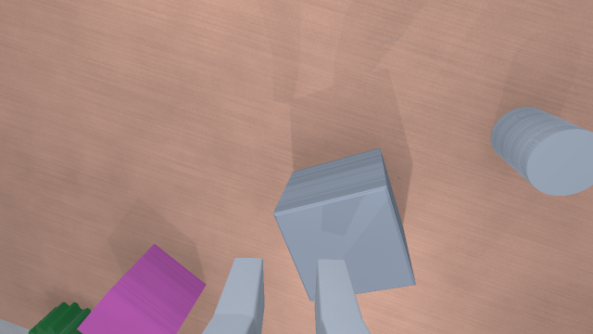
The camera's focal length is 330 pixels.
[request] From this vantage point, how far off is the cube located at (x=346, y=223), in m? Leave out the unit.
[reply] 0.13
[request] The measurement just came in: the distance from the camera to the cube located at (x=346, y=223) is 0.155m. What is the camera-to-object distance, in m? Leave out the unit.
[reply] 0.155
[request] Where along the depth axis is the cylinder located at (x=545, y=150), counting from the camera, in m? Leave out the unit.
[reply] 0.139
